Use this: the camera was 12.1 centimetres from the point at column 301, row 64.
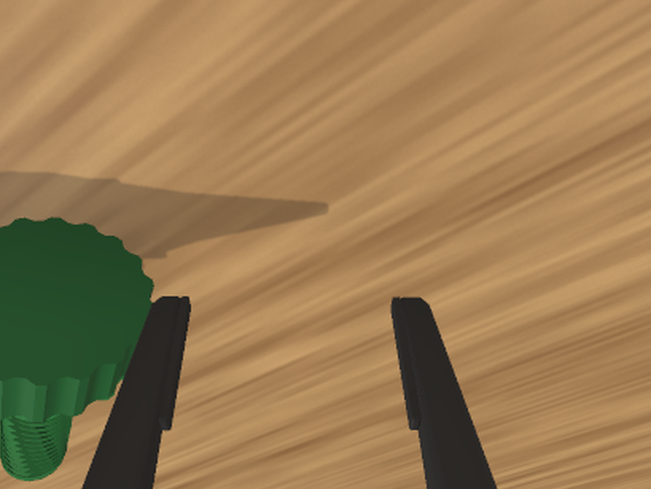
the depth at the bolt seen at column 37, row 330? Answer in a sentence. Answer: It's 12.4 centimetres away.
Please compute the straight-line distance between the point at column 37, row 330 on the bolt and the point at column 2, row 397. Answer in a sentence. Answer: I get 1.5 centimetres.
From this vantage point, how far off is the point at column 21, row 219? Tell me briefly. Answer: 14.3 centimetres.
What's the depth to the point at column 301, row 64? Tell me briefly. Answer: Depth: 12.1 centimetres.
